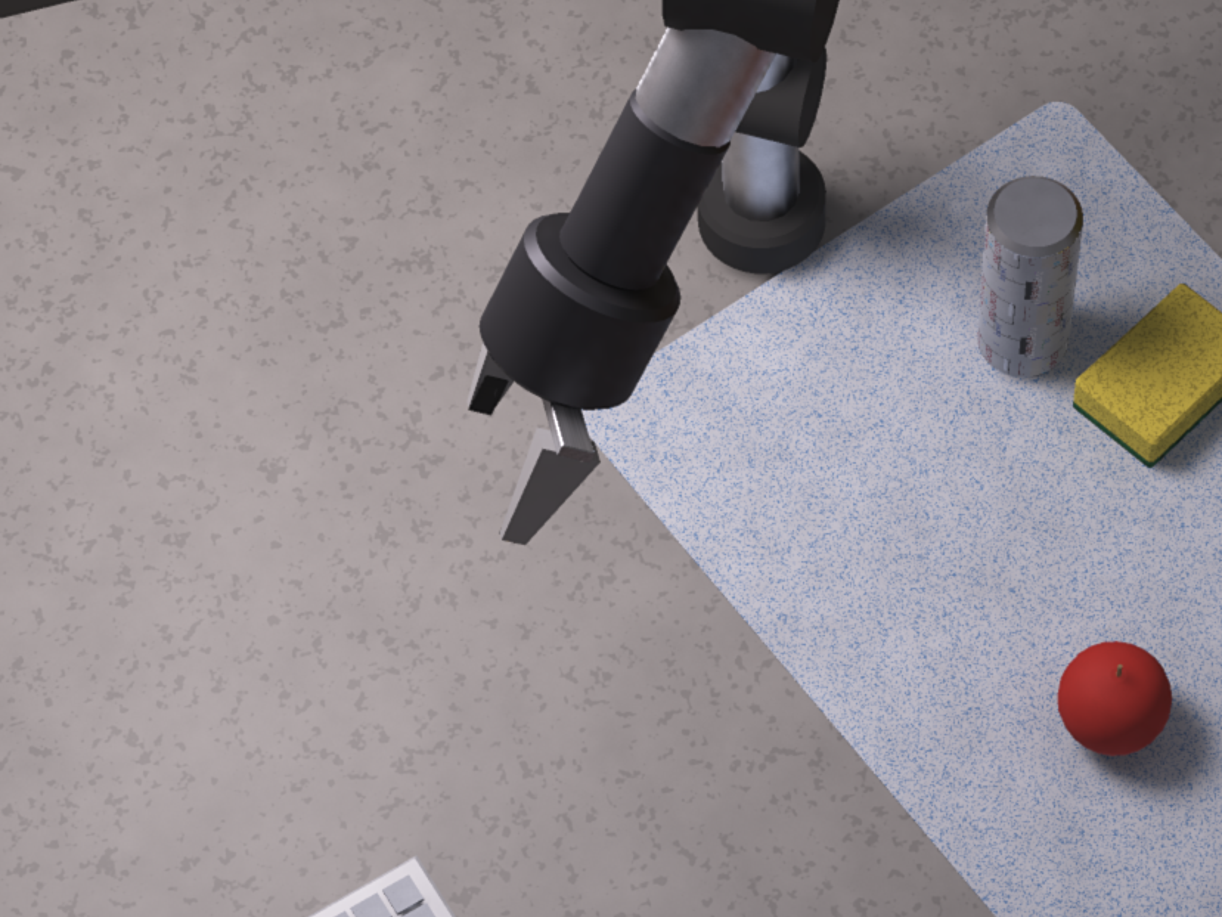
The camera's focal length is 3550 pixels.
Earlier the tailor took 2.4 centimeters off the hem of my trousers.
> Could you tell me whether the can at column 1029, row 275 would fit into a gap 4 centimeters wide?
No.
